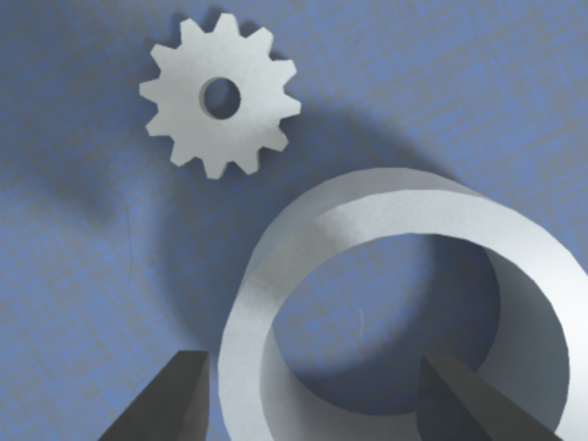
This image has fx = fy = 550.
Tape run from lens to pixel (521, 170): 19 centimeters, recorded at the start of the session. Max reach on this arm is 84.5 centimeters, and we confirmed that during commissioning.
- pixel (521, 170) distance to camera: 19 centimeters.
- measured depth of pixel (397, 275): 19.8 centimeters.
